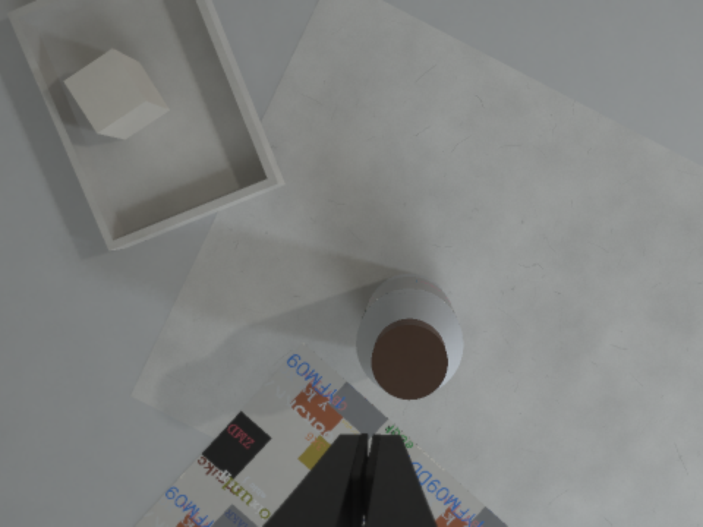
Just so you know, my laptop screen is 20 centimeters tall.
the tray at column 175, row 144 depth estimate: 33 centimeters
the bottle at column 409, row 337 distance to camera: 23 centimeters
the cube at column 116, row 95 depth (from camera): 30 centimeters
